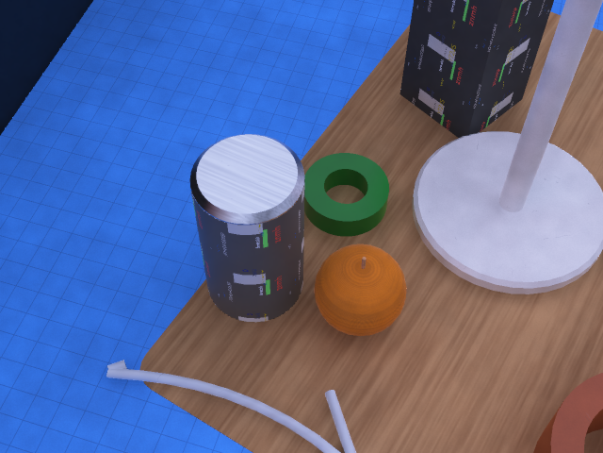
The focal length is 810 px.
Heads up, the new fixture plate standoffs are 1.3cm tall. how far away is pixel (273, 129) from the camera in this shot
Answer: 64.8cm
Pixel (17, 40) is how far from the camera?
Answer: 63.4cm
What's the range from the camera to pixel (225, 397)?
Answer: 51.2cm
